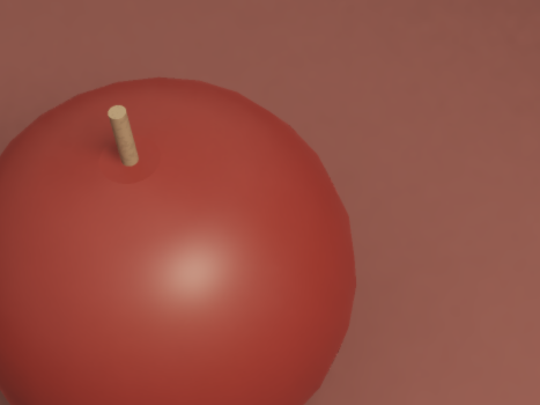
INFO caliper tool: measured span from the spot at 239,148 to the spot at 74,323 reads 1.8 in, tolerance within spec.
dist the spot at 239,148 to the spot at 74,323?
1.8 in
